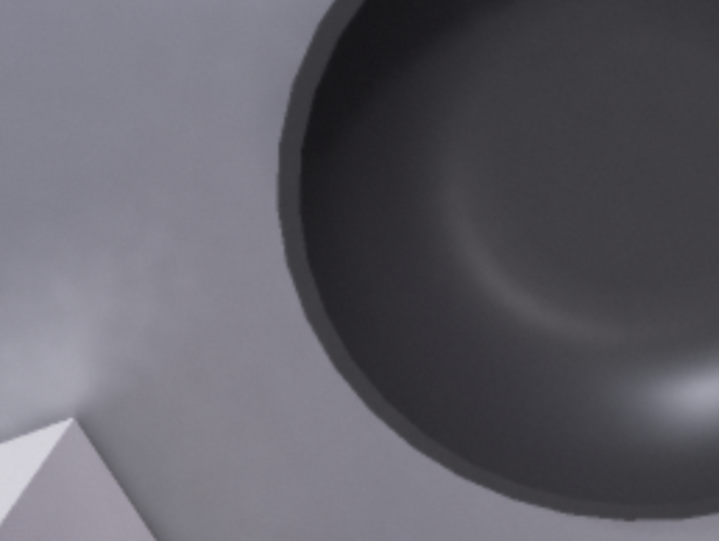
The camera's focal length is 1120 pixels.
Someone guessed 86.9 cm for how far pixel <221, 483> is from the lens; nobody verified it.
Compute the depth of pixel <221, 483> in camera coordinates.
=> 20.6 cm
